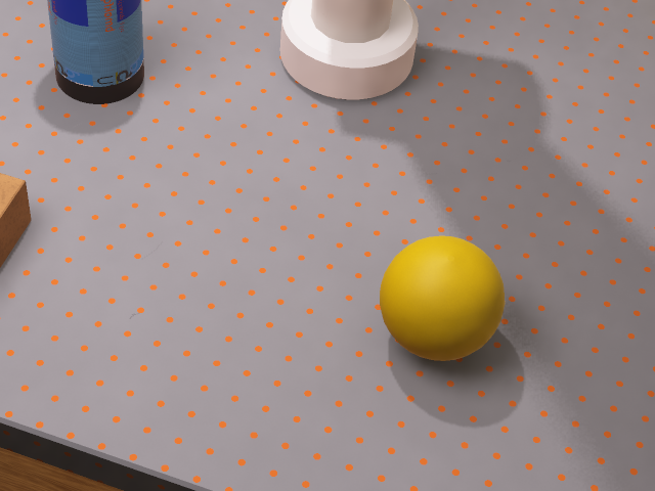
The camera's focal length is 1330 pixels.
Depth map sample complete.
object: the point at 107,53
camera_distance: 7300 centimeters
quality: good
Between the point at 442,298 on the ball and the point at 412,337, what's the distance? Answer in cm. 2.8 centimeters
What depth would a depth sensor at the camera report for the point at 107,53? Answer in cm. About 80.4 centimeters, going by the photo. Is 7300 centimeters a typo?
